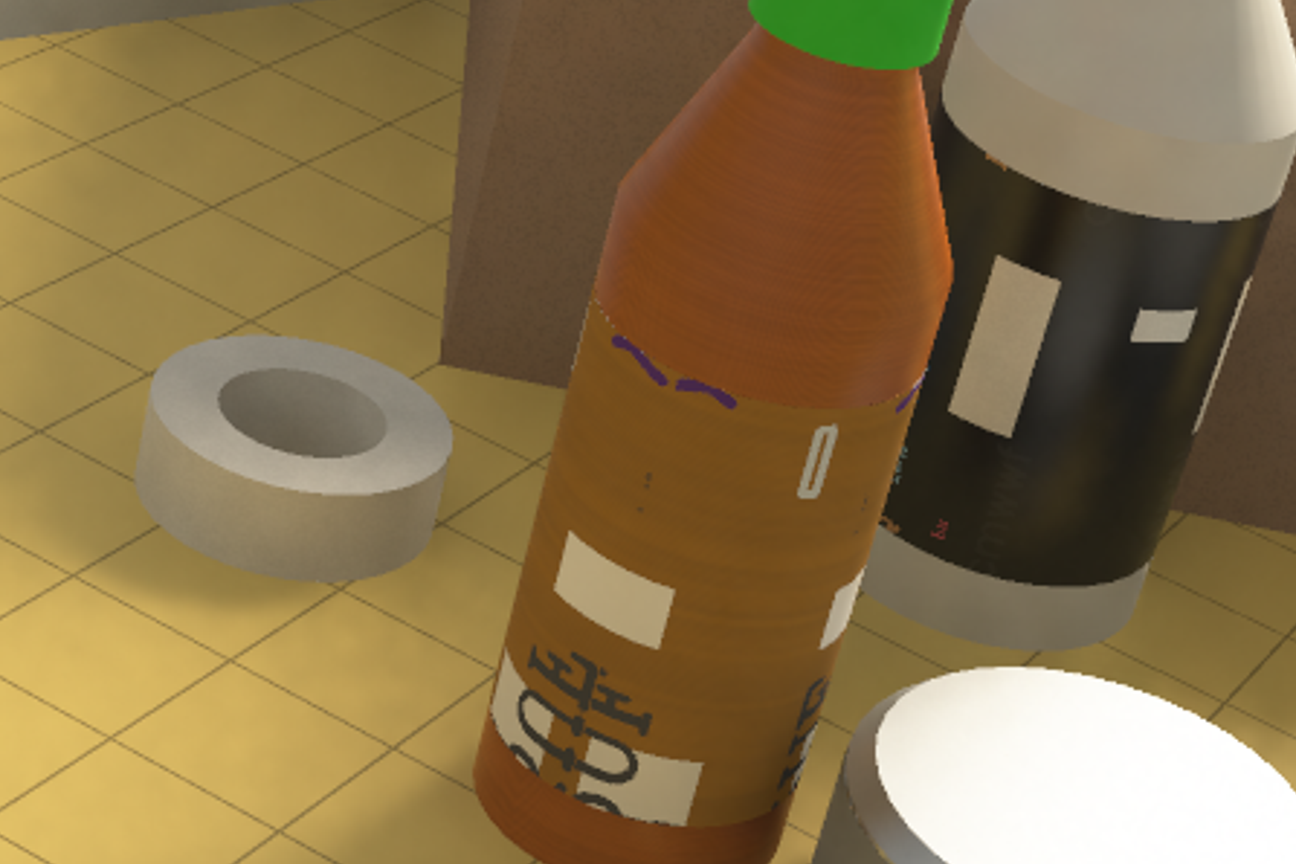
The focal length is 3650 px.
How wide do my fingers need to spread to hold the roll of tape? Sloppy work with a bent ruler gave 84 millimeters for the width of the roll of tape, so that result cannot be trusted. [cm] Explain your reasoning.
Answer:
Distance: about 67.1 cm
Opposite edges: (145, 426), (439, 491)
Apparent span = sqrt((439 - 145)^2 + (491 - 426)^2) = 301 px
Actual span = distance * apparent span / focal length = 67.1 * 301 / 3650 = 5.5 cm
